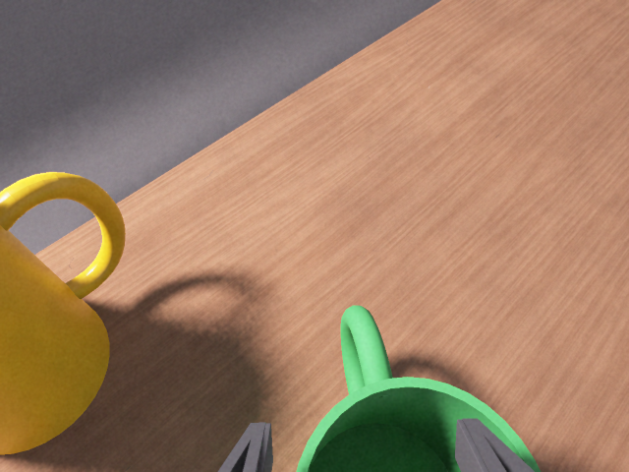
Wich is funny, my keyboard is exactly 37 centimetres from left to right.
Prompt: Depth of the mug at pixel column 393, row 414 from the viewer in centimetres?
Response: about 17.4 centimetres

